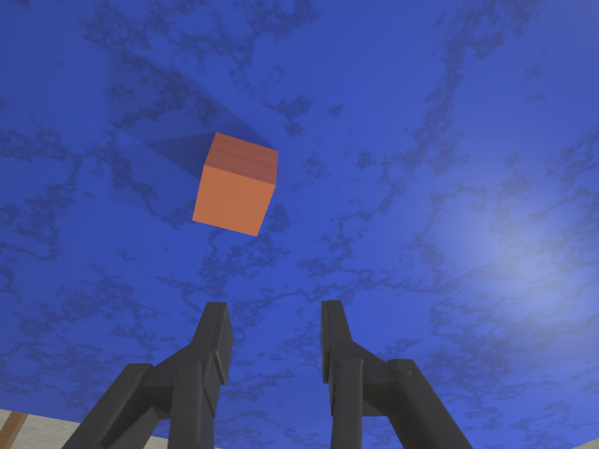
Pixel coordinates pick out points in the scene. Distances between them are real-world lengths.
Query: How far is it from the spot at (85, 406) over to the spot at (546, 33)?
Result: 64.2 centimeters.
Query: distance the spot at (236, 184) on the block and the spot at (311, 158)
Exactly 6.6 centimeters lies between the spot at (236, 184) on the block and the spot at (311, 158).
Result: 6.6 centimeters.
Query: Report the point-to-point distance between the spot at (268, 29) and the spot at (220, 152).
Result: 7.8 centimeters.
